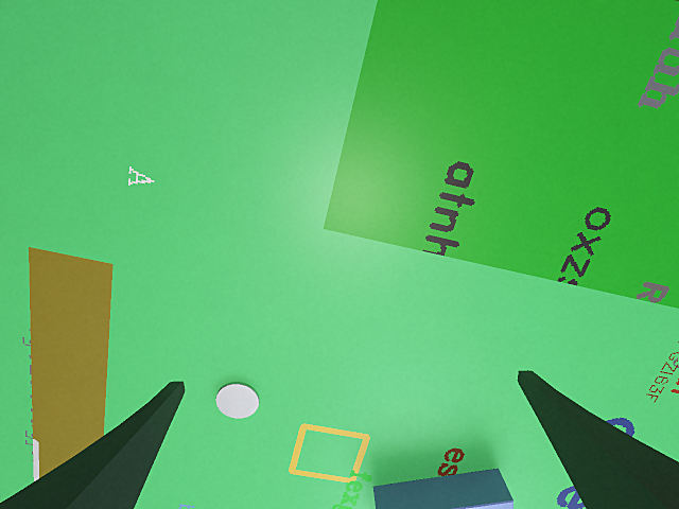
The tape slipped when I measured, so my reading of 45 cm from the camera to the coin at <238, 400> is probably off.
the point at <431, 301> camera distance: 19.8 cm.
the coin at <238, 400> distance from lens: 21.3 cm.
